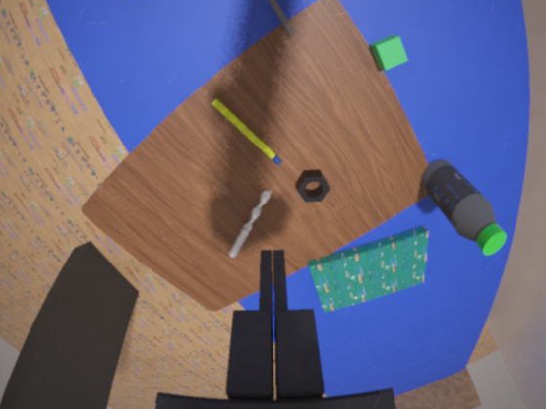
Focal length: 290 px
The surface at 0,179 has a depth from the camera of 1.21 m.
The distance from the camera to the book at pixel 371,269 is 0.41 m.
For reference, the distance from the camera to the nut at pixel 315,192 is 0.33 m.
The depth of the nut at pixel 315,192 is 0.33 m.
